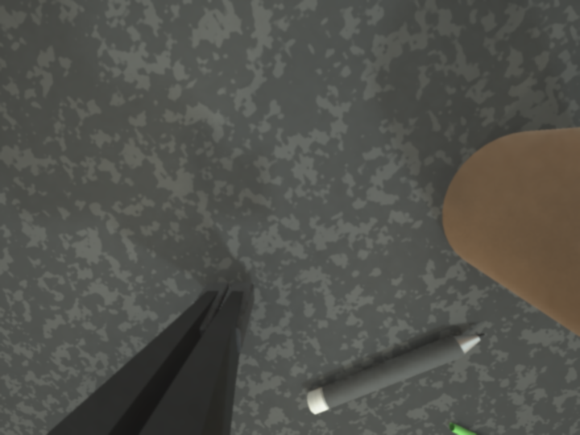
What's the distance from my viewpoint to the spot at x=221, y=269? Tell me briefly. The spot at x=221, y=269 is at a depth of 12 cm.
Depth: 12 cm.

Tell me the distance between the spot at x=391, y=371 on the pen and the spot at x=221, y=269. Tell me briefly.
It comes to 9.3 cm.

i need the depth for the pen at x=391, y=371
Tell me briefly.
That's 12.3 cm.

